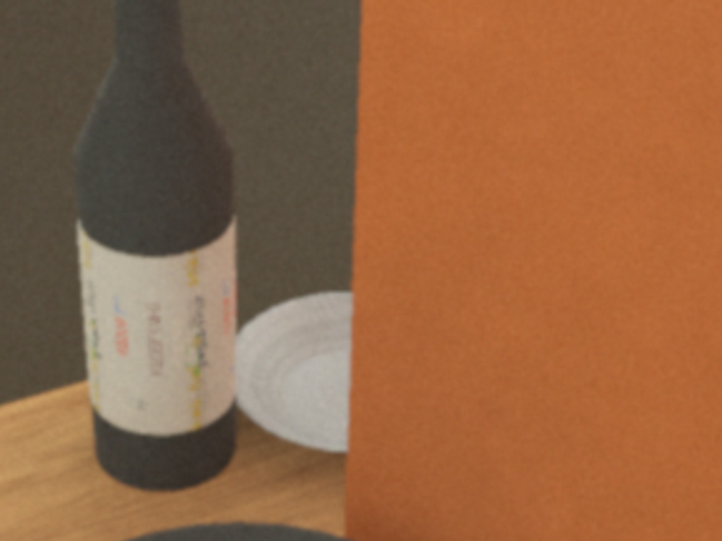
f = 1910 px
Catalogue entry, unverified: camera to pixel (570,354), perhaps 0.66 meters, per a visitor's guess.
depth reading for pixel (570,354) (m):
0.79
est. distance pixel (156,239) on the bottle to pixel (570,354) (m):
0.23
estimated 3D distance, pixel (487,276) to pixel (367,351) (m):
0.1
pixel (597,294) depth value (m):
0.76
